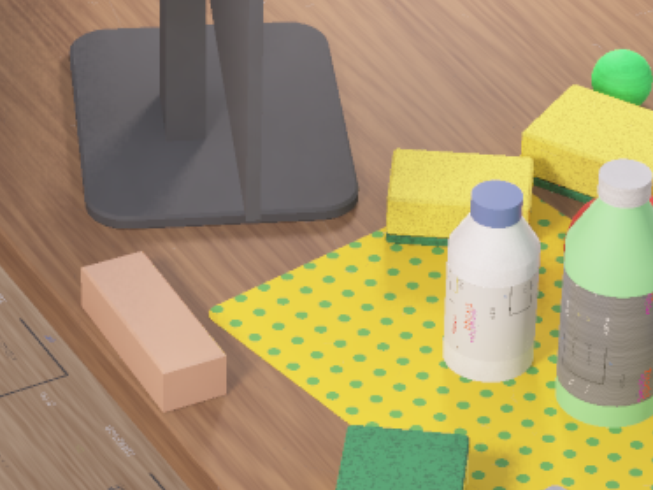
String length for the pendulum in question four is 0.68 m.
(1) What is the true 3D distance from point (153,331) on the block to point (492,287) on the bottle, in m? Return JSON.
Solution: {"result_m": 0.2}
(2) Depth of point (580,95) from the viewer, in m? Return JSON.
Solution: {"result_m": 2.43}
